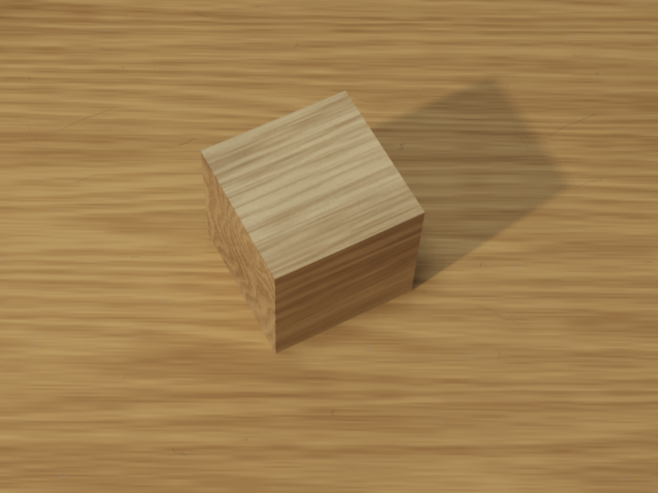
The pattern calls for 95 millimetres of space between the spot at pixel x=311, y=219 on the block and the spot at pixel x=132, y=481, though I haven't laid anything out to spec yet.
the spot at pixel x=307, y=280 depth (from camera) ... 368 millimetres
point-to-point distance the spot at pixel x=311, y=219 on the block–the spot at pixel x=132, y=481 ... 86 millimetres
